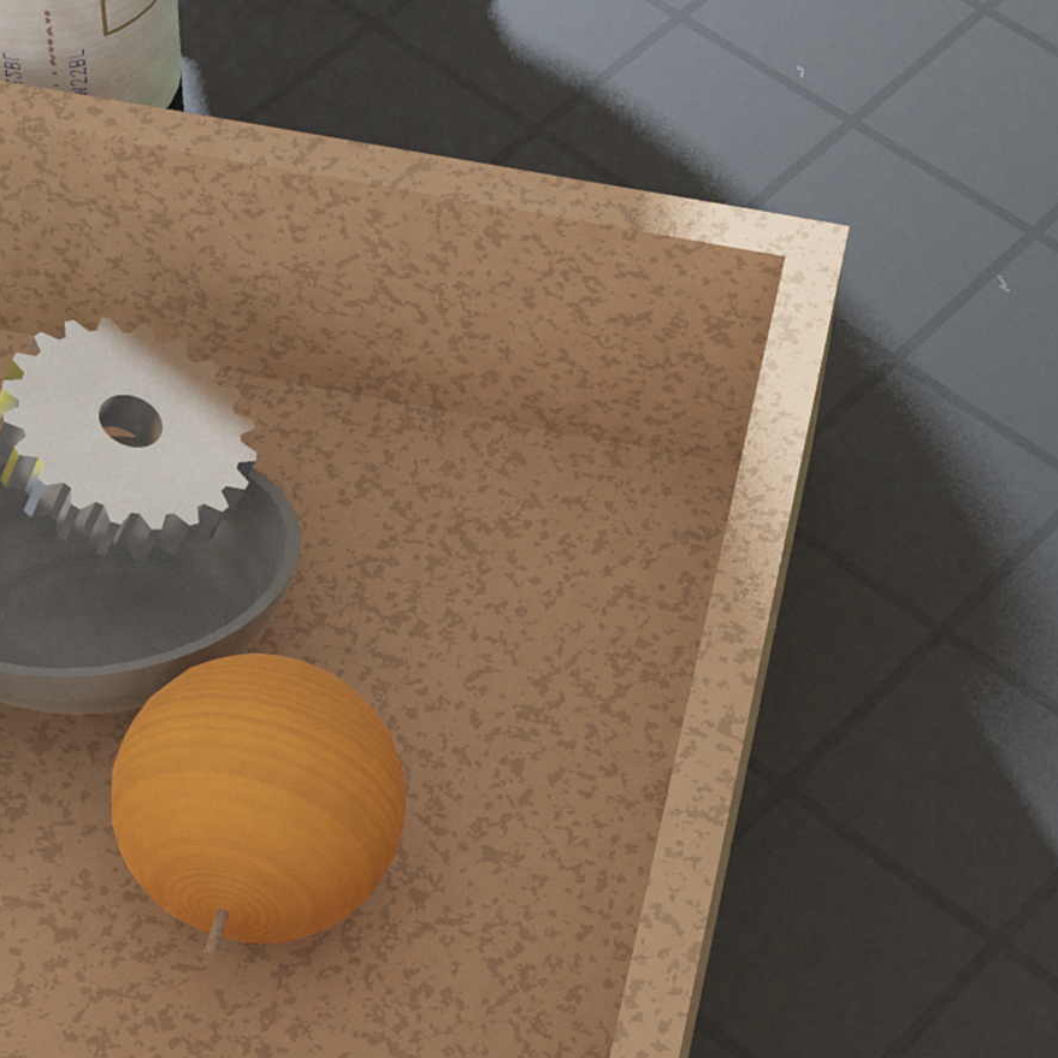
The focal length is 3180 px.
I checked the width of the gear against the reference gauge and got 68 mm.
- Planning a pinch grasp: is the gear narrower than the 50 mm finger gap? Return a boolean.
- False
